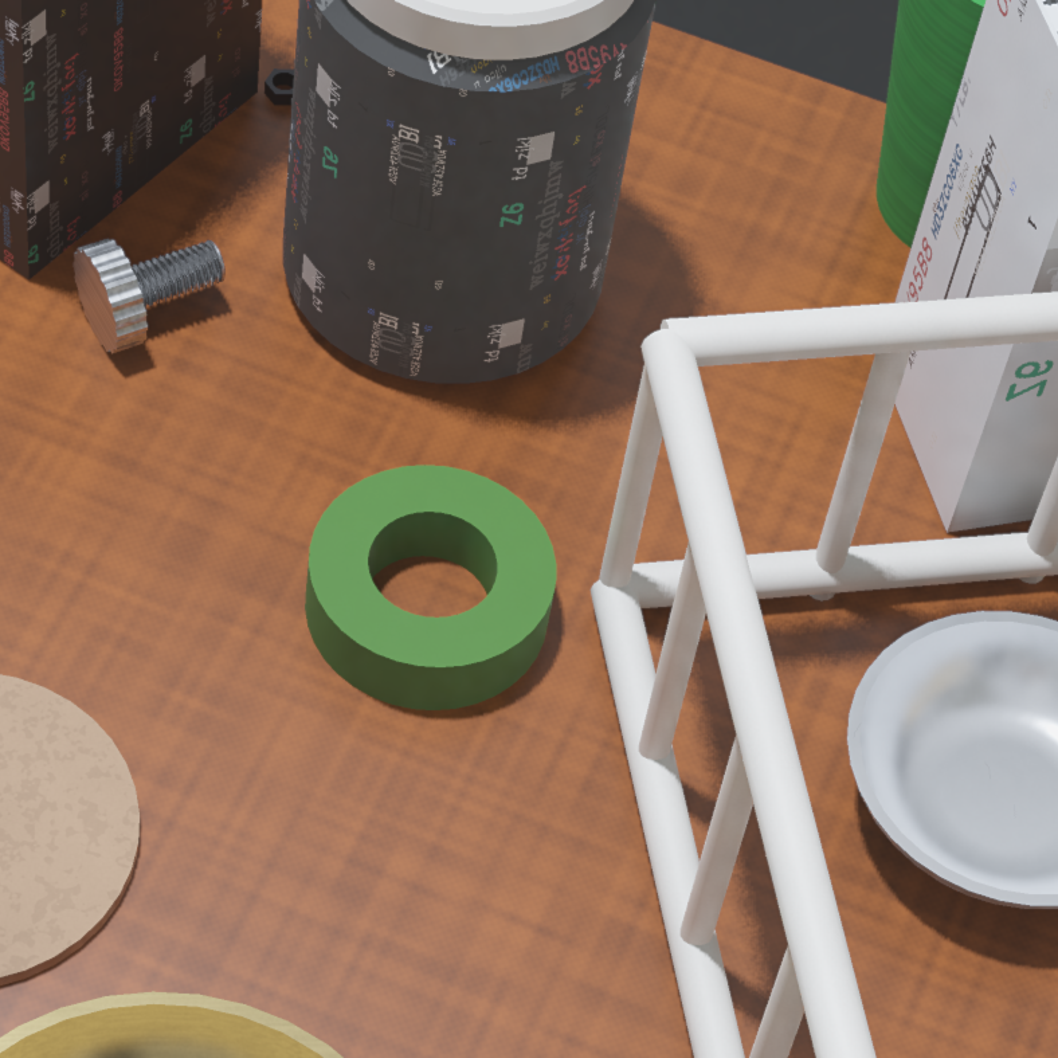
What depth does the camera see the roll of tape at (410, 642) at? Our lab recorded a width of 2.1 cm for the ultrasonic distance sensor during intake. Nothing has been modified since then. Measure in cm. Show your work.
Real size ≈ 6.0 cm
Edge pixels: (309, 563), (550, 611)
Apparent size = sqrt((550 - 309)^2 + (611 - 563)^2) = 246 px
Focal length ≈ 3280 px
Depth = focal length * real size / apparent size = 3280 * 6.0 / 246 = 80.0 cm
